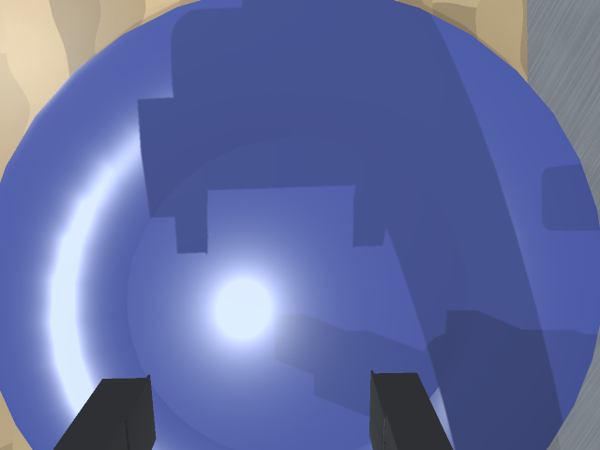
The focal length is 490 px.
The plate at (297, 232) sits 21.6 centimeters from the camera.
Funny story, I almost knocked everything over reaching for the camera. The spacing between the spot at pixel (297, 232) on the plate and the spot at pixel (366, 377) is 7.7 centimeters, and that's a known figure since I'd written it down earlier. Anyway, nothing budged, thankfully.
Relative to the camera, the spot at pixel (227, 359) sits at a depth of 22.7 centimeters.
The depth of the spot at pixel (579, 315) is 22 centimeters.
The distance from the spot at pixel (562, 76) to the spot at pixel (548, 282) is 9 centimeters.
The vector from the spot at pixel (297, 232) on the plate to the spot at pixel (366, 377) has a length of 7.7 centimeters.
